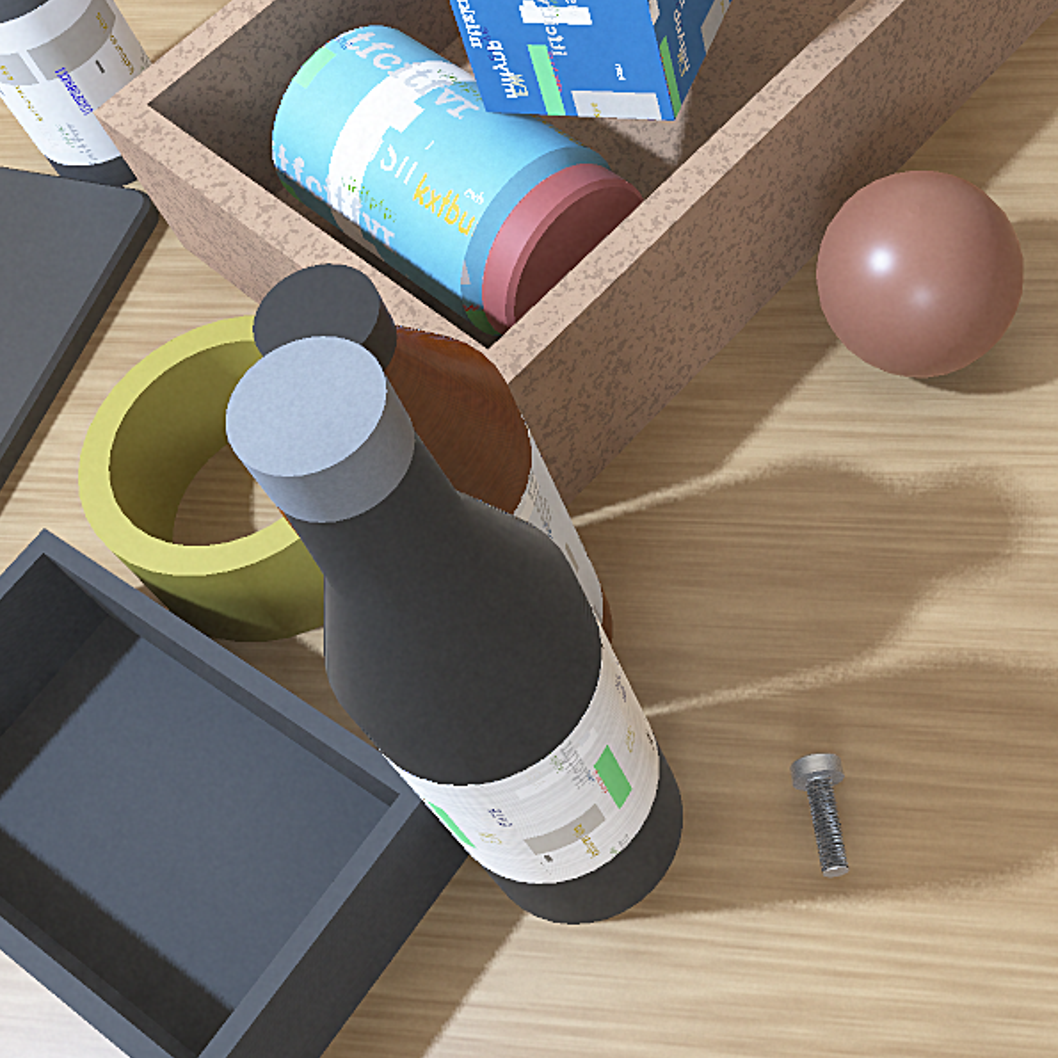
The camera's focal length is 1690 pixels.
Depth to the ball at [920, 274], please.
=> 51.3 centimetres.
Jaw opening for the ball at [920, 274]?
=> 6.4 centimetres.
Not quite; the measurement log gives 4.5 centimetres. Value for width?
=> 4.5 centimetres.
